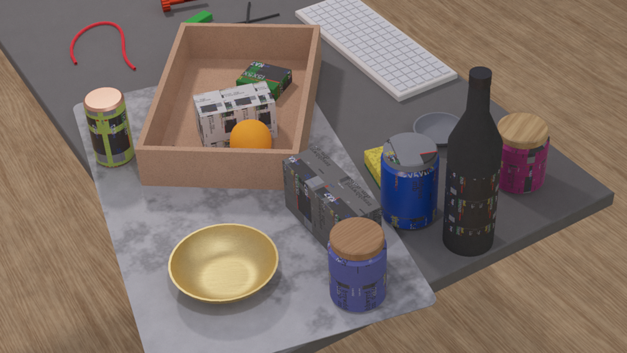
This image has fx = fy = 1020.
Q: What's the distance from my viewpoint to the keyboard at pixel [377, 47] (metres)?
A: Around 1.92 m.
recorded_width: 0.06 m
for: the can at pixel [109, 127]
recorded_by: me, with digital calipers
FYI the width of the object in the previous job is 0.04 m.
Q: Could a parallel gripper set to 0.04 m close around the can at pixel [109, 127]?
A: No
